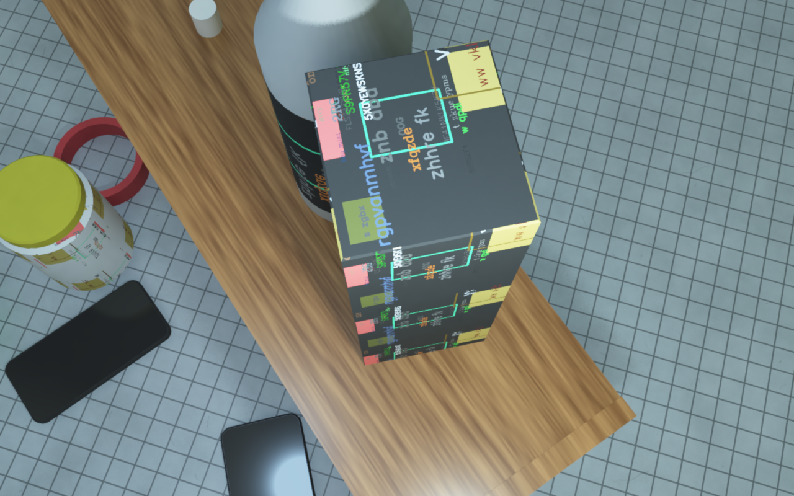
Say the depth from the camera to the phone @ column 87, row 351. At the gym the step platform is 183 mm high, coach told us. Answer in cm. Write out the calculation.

Actual size ~ 14.7 cm
Edge pixels: (20, 397), (155, 305)
Size in pixels = sqrt((155 - 20)**2 + (397 - 305)**2) = 163 px
Focal length ~ 780 px
Distance from the camera = focal length * actual size / size in pixels = 780 * 14.7 / 163 = 70.3 cm
